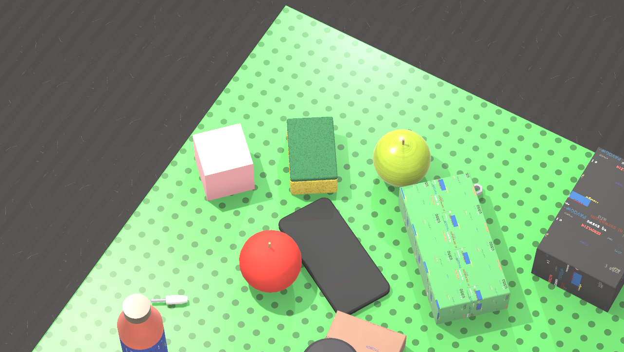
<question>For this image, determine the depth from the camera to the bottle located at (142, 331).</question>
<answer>1.87 m from the camera.</answer>
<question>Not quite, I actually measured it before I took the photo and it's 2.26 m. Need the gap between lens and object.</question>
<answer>2.26 m.</answer>
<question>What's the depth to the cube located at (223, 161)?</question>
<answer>The depth is 2.47 m.</answer>
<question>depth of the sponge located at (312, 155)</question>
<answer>The camera is 2.51 m from the sponge located at (312, 155).</answer>
